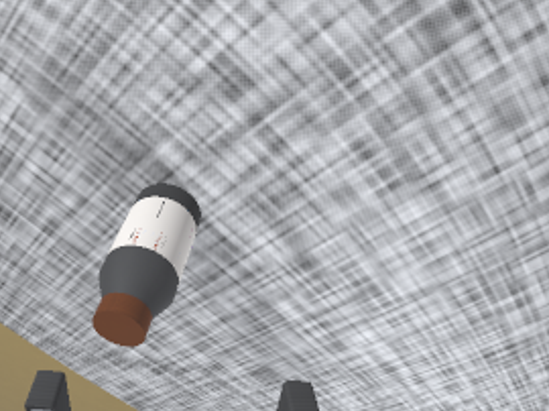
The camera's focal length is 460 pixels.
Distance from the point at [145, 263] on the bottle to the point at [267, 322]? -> Approximately 15.8 cm.
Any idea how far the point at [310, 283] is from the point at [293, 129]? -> Approximately 12.4 cm.
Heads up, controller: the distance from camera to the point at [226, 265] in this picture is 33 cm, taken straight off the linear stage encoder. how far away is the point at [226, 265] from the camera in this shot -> 33 cm.
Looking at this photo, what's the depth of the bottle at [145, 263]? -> Approximately 23.4 cm.
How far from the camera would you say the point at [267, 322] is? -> Approximately 36.4 cm.
